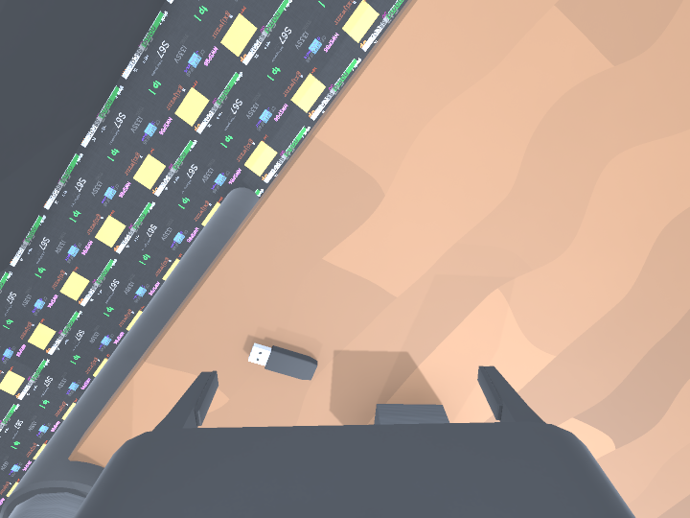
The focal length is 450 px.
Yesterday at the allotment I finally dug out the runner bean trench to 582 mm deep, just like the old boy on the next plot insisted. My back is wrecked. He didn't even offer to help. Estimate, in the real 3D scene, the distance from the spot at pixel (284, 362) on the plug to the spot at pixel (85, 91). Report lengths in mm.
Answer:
~869 mm
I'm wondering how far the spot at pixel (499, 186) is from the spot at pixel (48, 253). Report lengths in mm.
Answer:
Roughly 1231 mm in a straight line.
